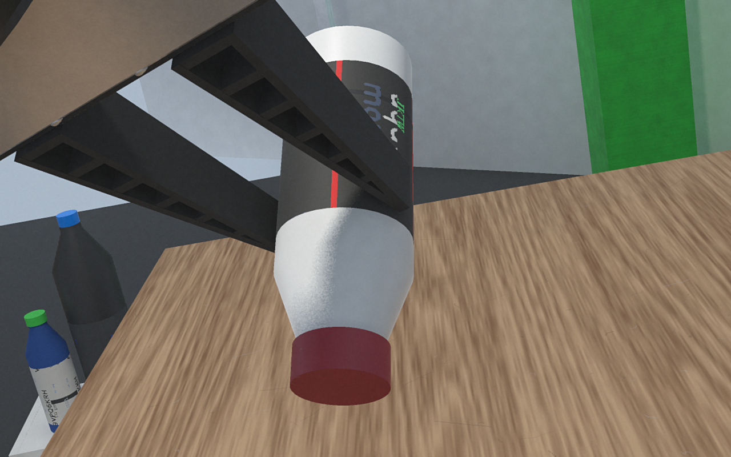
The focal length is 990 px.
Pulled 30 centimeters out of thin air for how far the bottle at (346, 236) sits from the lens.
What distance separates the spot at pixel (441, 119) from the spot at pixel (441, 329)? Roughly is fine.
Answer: 336 centimeters
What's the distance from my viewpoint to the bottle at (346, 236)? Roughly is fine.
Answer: 29 centimeters
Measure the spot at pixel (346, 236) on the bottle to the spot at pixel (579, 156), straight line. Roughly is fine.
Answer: 352 centimeters
